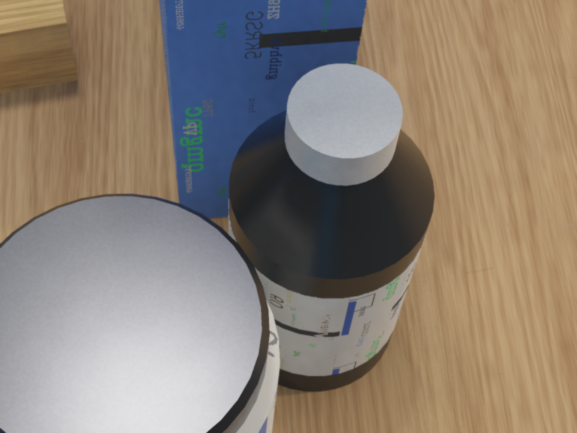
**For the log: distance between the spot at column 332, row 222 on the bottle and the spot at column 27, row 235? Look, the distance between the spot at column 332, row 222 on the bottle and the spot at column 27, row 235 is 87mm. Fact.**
87mm.

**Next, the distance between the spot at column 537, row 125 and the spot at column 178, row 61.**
Roughly 191mm.

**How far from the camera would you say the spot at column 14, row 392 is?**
Roughly 263mm.

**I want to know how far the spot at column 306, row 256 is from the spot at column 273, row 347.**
Roughly 34mm.

